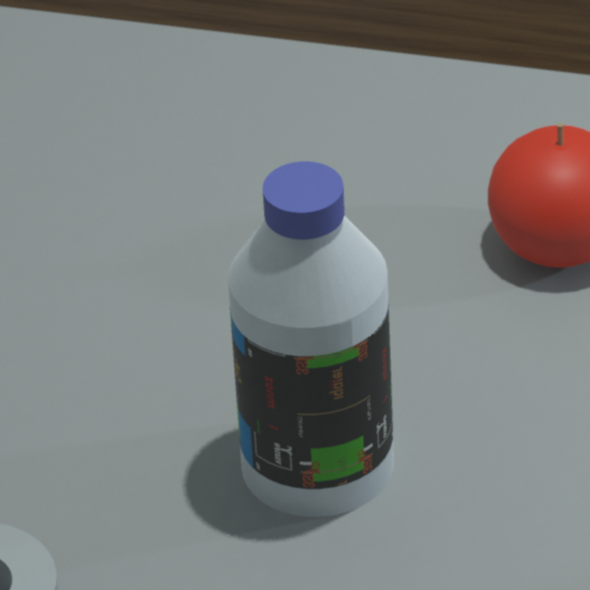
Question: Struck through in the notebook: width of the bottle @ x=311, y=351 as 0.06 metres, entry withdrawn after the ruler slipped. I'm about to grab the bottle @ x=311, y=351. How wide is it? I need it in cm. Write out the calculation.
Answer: Depth ≈ 139.3 cm
Edges: (232, 342), (389, 335)
Apparent size = √((389 - 232)² + (342 - 335)²) = 157 px
Focal length ≈ 3680 px
Actual size = depth × apparent size / focal length = 139.3 × 157 / 3680 = 5.9 cm
